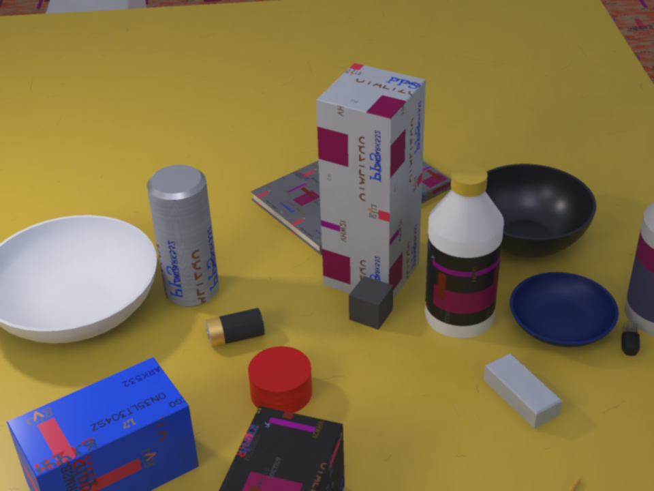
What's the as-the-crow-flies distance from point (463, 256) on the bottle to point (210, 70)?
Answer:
58.7cm
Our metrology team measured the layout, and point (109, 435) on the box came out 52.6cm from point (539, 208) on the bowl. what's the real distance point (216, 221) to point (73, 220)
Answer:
15.1cm
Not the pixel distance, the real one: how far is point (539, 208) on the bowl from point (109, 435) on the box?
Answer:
52.6cm
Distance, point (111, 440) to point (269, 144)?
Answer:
52.1cm
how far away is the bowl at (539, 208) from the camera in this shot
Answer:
107.6cm
